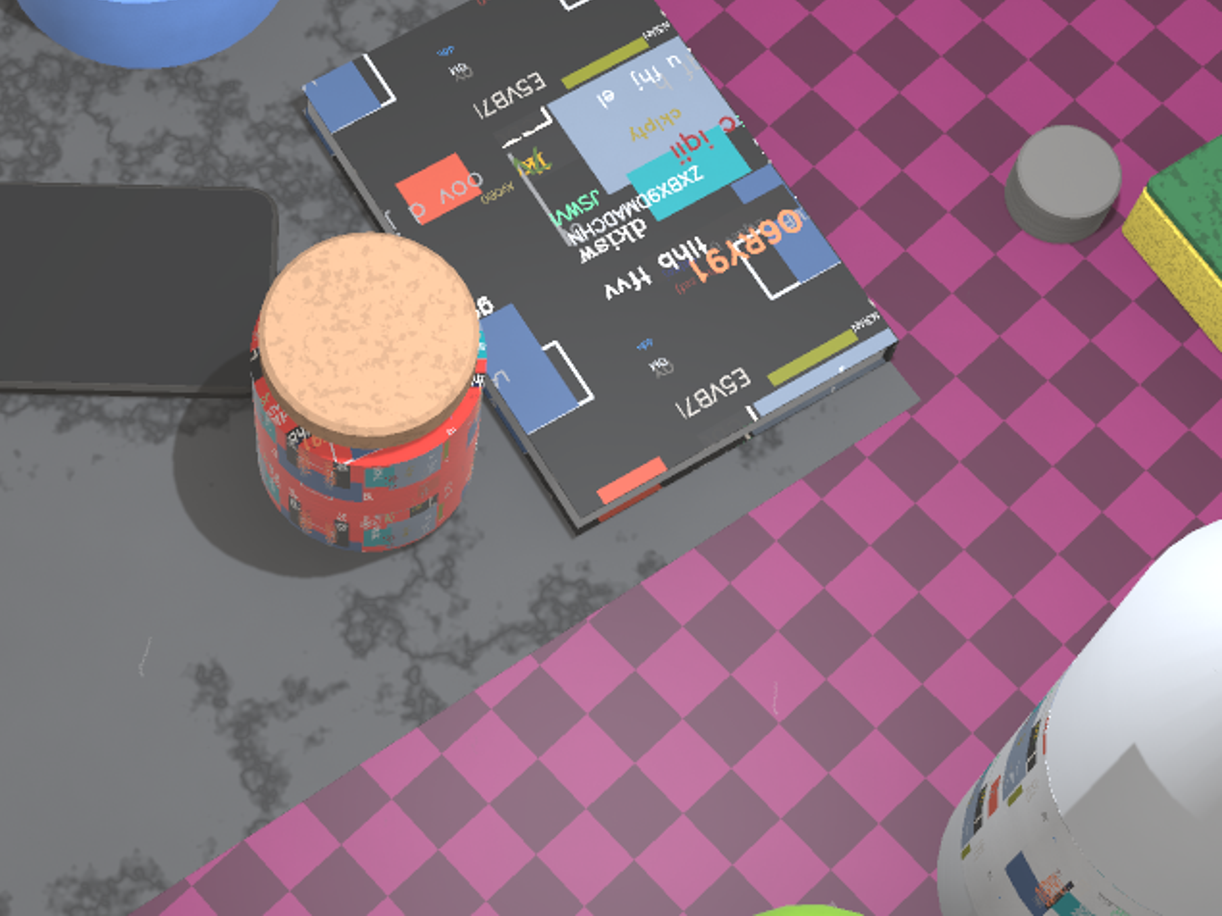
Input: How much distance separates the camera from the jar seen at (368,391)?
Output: About 33.9 inches.
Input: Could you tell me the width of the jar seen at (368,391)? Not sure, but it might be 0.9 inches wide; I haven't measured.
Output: About 2.8 inches.
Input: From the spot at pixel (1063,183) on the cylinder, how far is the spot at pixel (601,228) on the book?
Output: About 6.3 inches.
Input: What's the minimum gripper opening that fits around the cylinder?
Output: About 1.4 inches.
